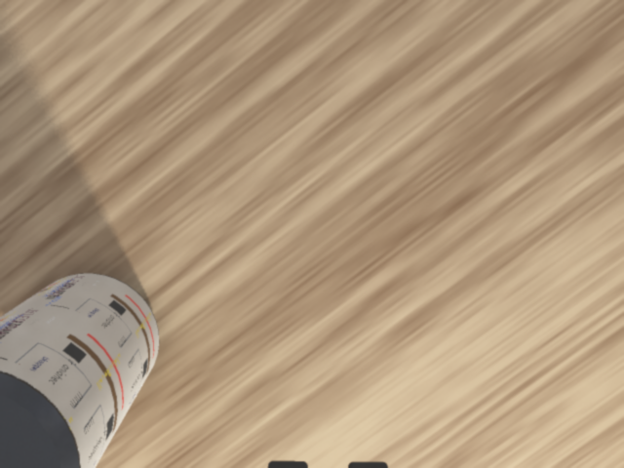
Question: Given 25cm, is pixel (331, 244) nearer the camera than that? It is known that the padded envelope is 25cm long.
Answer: No

